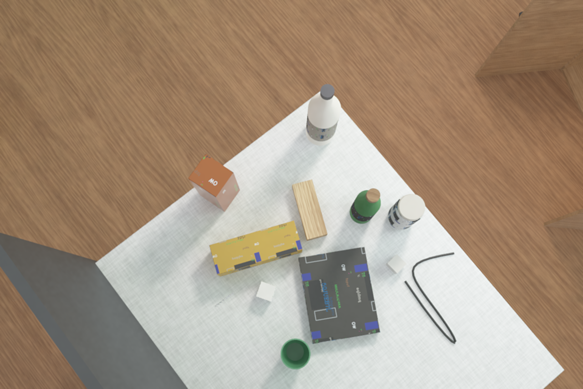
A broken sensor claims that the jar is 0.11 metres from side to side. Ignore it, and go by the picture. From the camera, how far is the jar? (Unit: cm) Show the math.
Physical size ≈ 6.3 cm
Opposite edges: (396, 201), (416, 221)
Size in pixels = sqrt((416 - 396)^2 + (221 - 201)^2) = 28 px
Focal length ≈ 630 px
Depth = focal length * physical size / size in pixels = 630 * 6.3 / 28 = 141.8 cm
